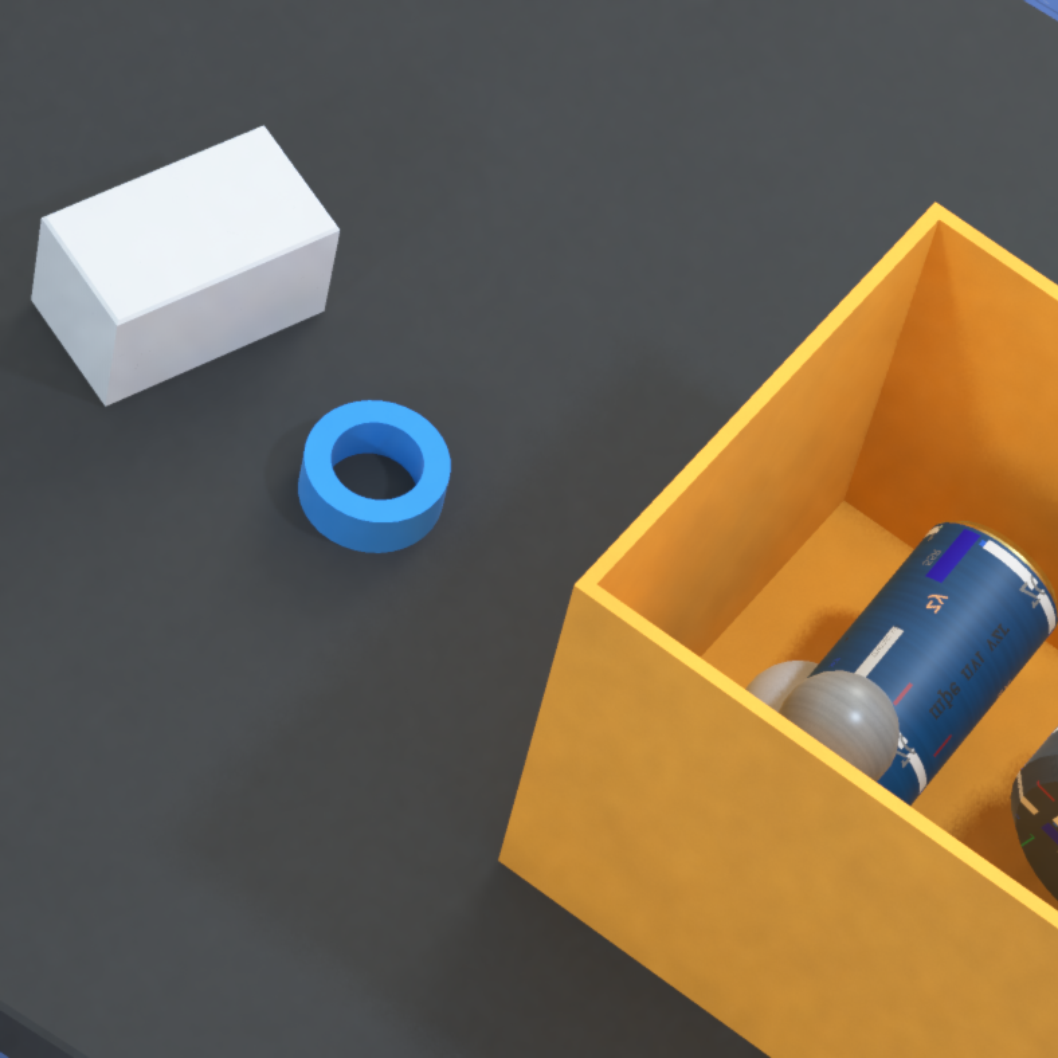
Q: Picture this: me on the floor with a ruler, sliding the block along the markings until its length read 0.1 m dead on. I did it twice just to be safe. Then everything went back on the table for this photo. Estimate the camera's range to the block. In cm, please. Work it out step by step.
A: Physical size = 10.0 cm (from the question)
Endpoints: (47, 323), (319, 205)
Size in the image = √((319 − 47)² + (323 − 205)²) = 296 px
Focal length ≈ 5770 px
Depth = focal length × physical size / size in the image = 5770 × 10.0 / 296 = 194.9 cm
